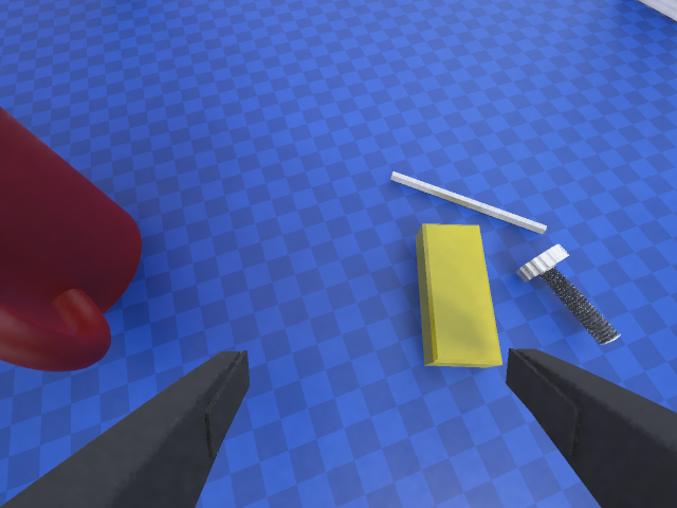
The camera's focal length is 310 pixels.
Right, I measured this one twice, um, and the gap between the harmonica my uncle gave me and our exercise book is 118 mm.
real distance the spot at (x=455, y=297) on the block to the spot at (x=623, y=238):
94 mm.
